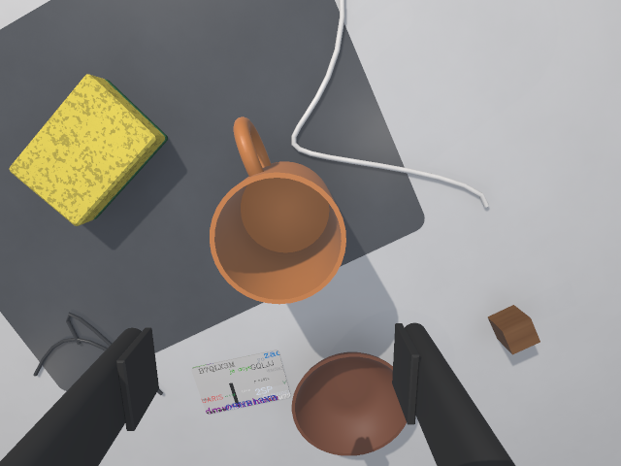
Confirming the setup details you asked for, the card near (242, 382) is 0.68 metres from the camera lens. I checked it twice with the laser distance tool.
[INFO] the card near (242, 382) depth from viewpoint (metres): 0.68
